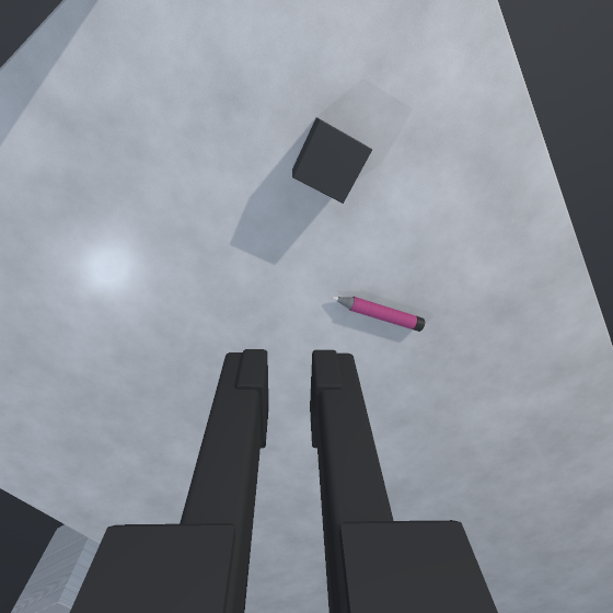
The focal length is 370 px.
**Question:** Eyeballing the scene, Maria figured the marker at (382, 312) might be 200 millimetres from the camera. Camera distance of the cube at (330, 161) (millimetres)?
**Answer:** 267 millimetres

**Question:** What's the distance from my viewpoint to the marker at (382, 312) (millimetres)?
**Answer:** 363 millimetres

